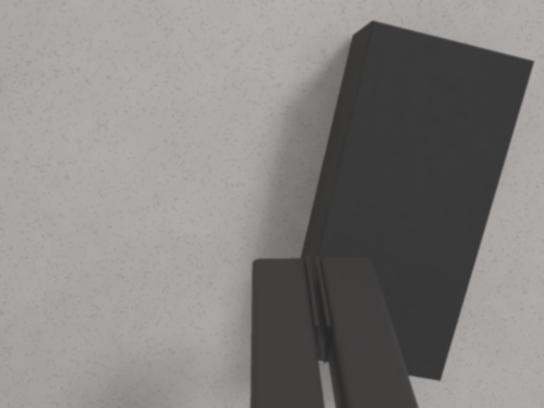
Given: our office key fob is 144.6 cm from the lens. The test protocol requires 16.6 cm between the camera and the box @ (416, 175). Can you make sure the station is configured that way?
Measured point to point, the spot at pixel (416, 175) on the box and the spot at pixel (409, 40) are 4.1 cm apart.
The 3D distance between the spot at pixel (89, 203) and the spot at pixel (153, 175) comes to 2.5 cm.
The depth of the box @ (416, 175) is 14.9 cm.
